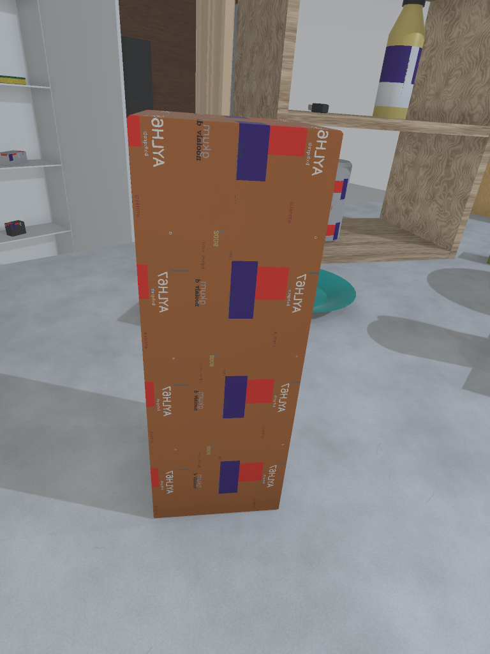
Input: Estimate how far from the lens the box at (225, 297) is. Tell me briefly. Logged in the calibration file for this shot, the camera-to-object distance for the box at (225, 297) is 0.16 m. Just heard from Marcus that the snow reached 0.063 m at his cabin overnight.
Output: 0.16 m.
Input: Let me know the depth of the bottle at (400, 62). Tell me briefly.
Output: Depth: 0.574 m.
